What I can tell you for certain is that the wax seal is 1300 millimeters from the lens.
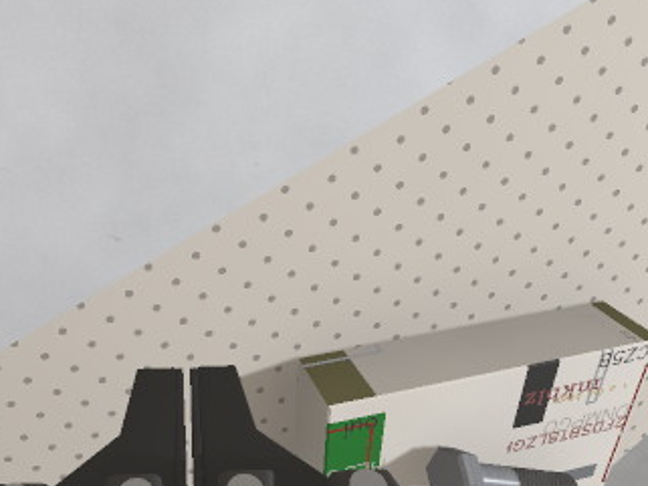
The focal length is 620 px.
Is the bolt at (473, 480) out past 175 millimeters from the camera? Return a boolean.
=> true
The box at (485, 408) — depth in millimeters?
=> around 240 millimeters
